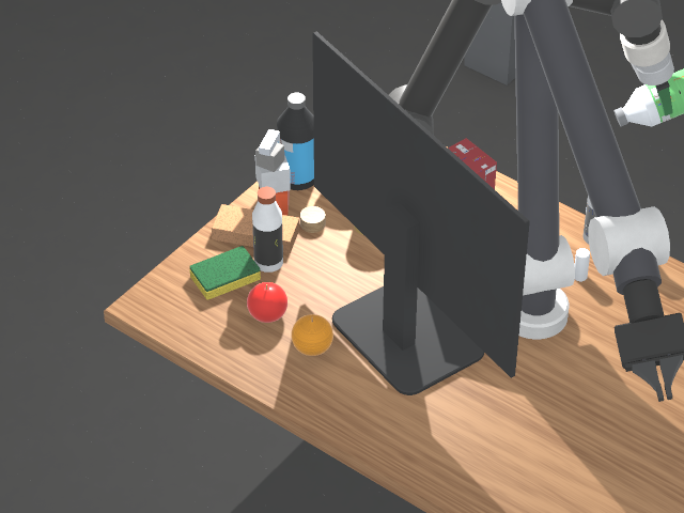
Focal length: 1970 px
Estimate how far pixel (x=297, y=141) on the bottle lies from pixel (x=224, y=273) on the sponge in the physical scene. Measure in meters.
0.27

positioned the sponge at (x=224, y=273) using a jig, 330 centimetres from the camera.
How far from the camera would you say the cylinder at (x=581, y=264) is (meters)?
3.29

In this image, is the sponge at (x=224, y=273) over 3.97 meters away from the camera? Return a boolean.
false

